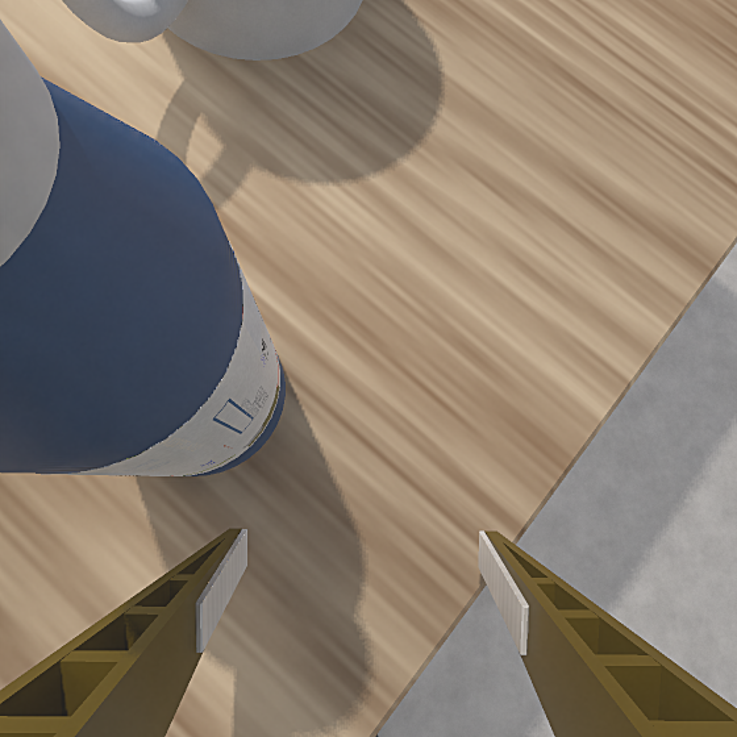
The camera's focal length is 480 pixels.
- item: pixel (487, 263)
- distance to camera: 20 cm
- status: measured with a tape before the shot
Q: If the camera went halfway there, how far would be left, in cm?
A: 10
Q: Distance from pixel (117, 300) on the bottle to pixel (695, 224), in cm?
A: 24
